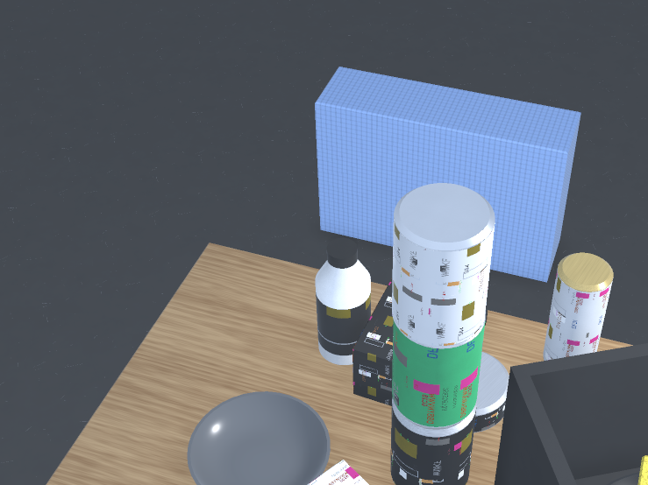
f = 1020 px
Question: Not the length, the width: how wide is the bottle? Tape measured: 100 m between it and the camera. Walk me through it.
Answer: 100 m can't be right, so I'll go by the picture.
Distance ≈ 101.7 cm
Endpoints: (316, 301), (370, 301)
Span in pixels = 370 - 316 = 54 px
Real span = distance · span in pixels / focal length = 101.7 · 54 / 1020 = 5.4 cm
